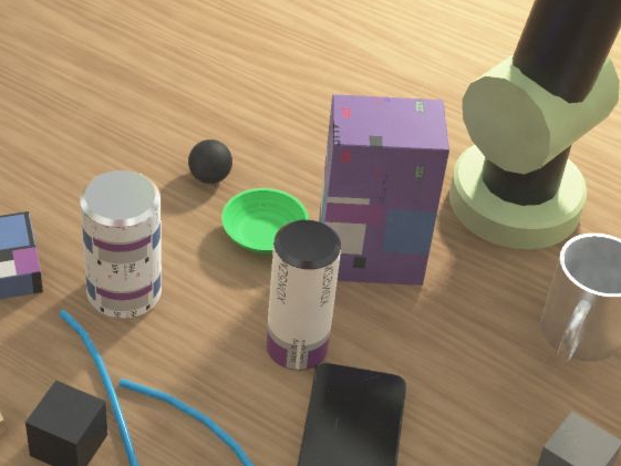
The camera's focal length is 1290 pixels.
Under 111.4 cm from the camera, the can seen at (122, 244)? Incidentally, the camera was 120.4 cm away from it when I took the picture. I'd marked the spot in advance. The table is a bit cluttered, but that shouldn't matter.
No
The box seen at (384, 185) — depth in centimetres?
Approx. 124.4 cm
